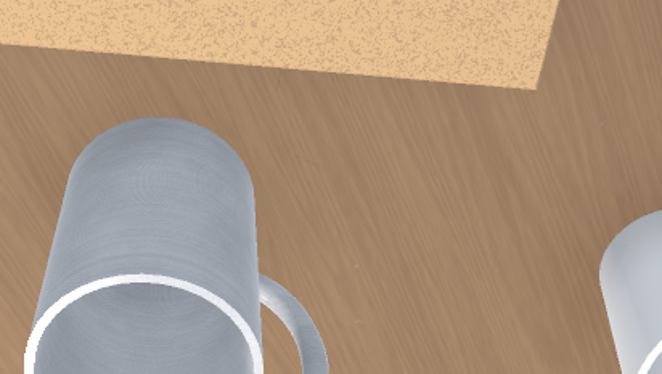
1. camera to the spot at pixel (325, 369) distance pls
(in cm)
Approx. 41.3 centimeters.
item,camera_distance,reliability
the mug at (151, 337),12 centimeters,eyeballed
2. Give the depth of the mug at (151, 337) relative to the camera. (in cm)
Approx. 42.9 centimeters.
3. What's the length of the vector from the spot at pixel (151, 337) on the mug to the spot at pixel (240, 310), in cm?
Approx. 9.3 centimeters.
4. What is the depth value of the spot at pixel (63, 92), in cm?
Approx. 42.5 centimeters.
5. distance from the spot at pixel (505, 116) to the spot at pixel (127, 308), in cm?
Approx. 16.7 centimeters.
